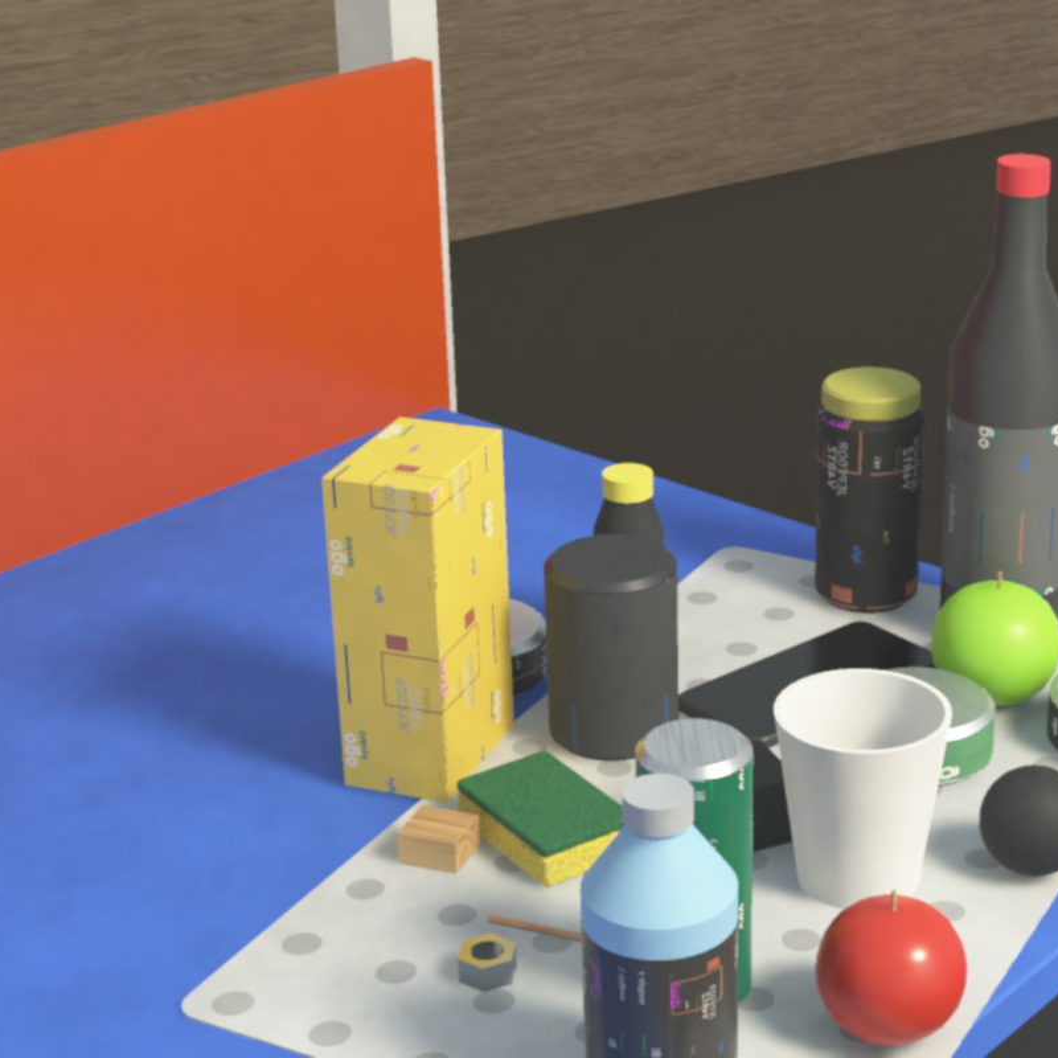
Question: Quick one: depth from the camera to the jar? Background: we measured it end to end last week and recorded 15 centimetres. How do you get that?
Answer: Actual size ≈ 15.0 cm (given)
Edge pixels: (866, 613), (871, 368)
Size in pixels = √((871 − 866)² + (613 − 368)²) = 245 px
Focal length ≈ 2320 px
Depth = focal length × actual size / size in pixels = 2320 × 15.0 / 245 = 142.0 cm
